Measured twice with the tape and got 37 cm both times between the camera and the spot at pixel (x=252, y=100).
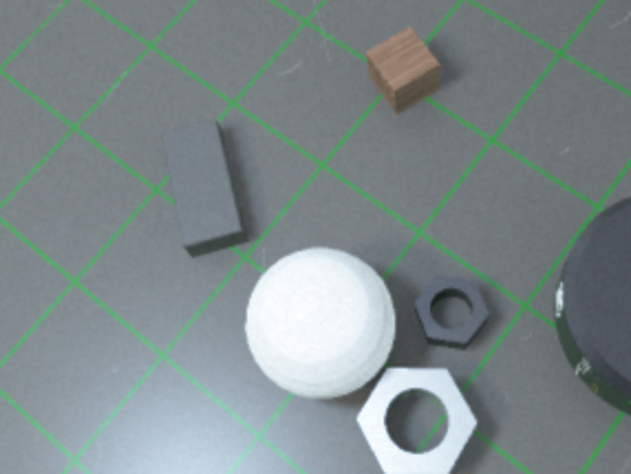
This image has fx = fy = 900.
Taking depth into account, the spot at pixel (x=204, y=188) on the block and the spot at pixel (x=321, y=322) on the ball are 9 cm apart.
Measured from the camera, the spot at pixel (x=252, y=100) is 37 cm away.
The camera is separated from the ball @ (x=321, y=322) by 28 cm.
